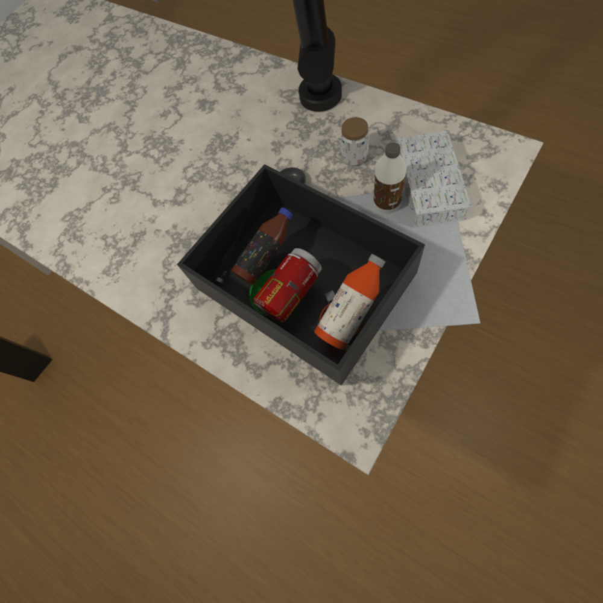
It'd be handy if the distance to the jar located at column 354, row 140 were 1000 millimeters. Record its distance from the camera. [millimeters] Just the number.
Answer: 976
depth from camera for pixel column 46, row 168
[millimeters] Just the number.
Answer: 1182
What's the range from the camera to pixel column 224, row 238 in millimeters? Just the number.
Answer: 937
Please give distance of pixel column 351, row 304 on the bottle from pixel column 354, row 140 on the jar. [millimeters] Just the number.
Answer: 437
